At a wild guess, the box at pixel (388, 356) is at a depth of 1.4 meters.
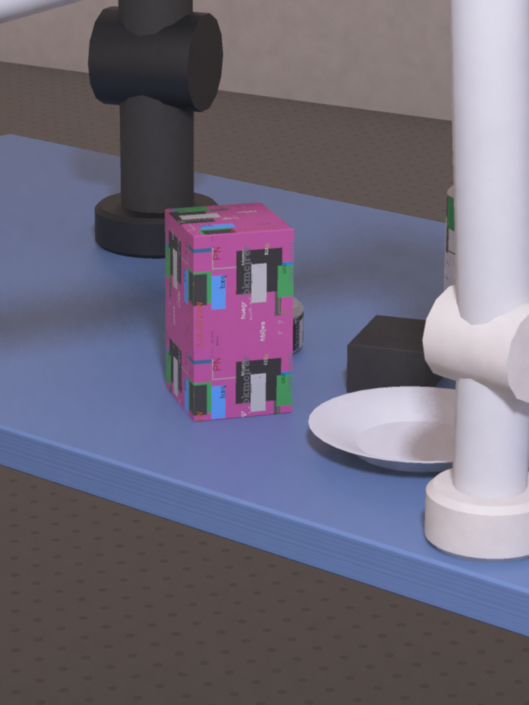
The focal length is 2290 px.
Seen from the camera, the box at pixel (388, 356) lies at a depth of 1.6 meters.
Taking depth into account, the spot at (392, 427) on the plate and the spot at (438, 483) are 0.2 meters apart.
